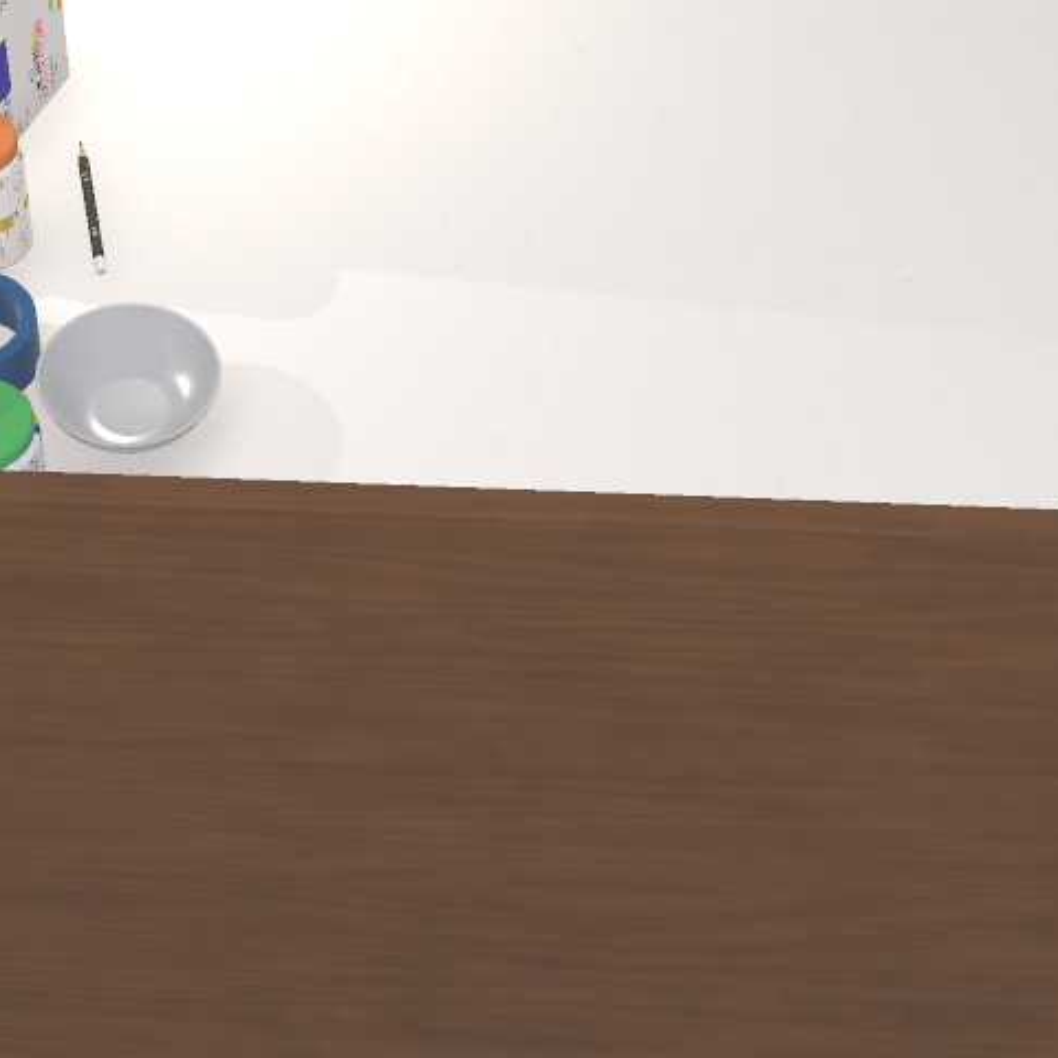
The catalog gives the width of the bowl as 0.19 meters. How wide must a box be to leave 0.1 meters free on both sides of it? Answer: 0.39 meters
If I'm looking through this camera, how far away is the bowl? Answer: approx. 2.64 meters
